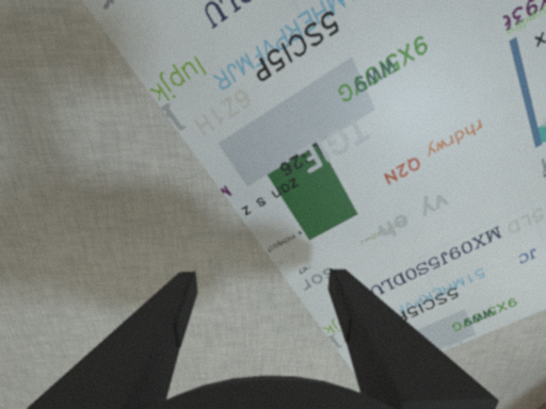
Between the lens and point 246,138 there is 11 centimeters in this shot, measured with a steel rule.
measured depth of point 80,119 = 11 centimeters
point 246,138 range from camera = 11 centimeters
